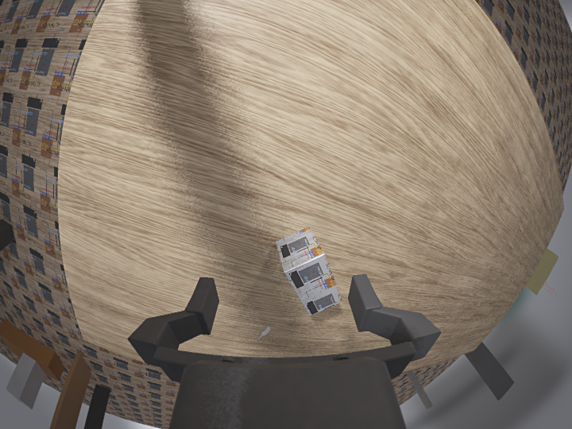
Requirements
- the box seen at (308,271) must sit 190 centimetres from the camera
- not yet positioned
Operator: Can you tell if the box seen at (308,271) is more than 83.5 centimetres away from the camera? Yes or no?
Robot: no
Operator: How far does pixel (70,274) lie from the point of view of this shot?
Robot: roughly 26.5 centimetres
